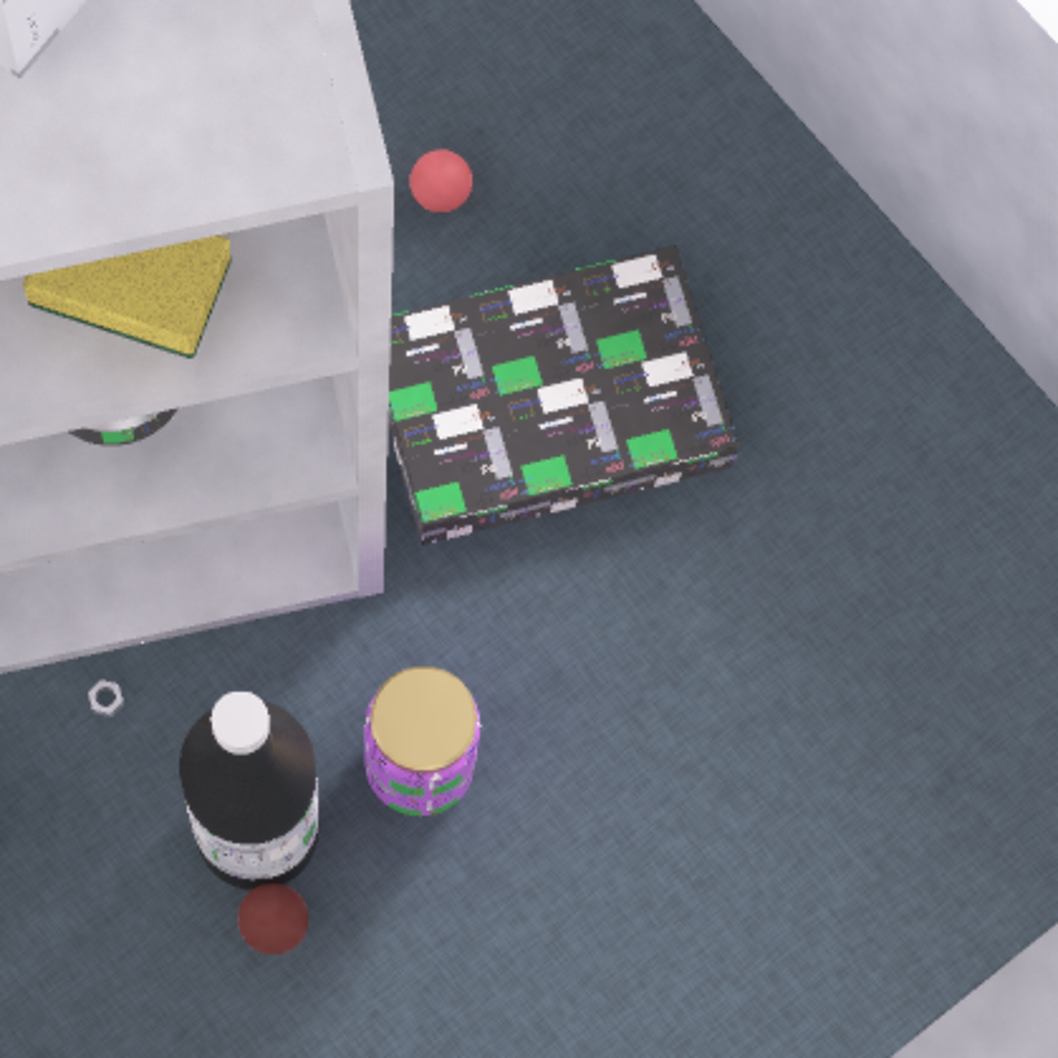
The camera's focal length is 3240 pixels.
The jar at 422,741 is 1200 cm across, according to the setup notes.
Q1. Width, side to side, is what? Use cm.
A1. That 1200 cm doesn't fit this picture. I'd estimate 6 cm.

